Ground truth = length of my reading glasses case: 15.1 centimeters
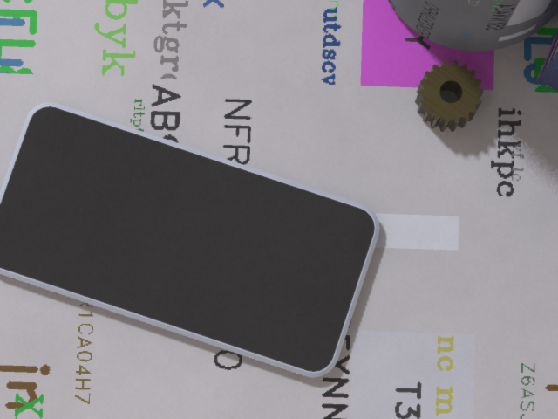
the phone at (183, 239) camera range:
72 centimeters
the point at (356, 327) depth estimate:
72.4 centimeters
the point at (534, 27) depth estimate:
71.5 centimeters
